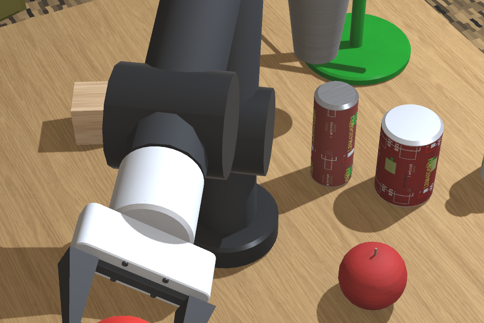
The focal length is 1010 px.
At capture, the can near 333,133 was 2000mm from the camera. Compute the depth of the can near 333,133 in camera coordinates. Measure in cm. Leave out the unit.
200

